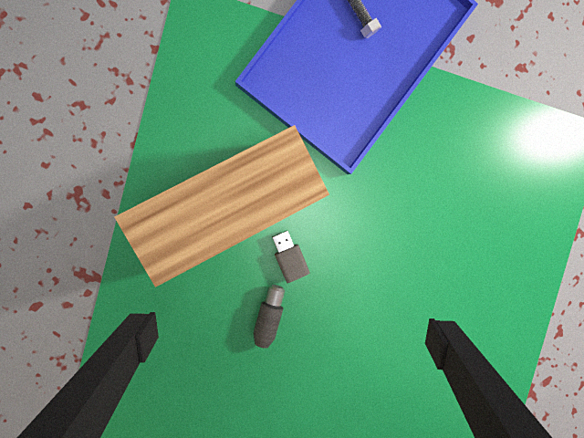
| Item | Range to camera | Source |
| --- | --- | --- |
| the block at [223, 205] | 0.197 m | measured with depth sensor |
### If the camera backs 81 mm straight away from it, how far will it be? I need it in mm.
278 mm

